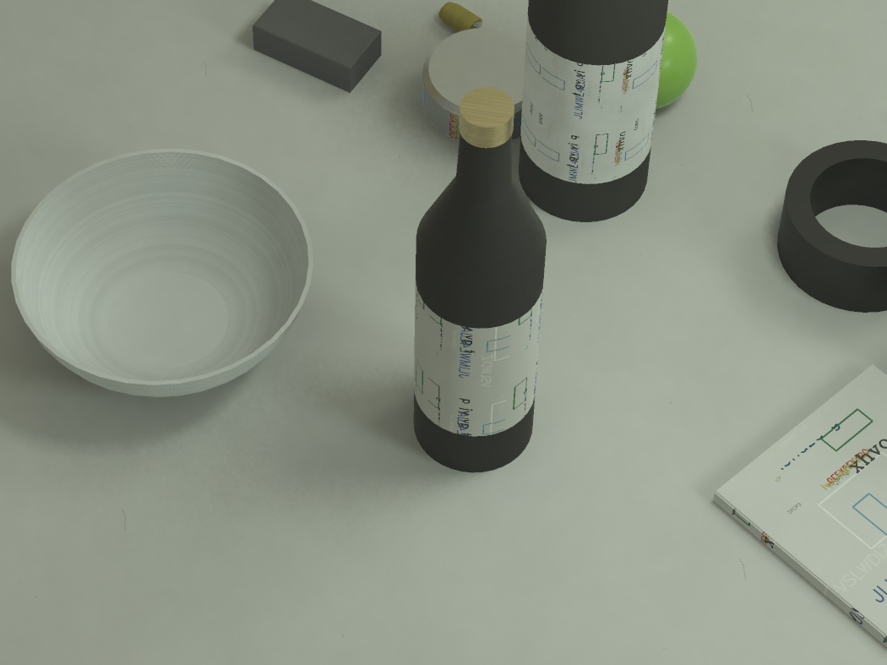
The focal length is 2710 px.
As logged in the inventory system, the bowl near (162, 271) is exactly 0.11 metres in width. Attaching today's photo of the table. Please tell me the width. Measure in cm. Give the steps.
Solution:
True size ≈ 11.0 cm, as given
There's nothing to calculate: the width is 11.0 cm.
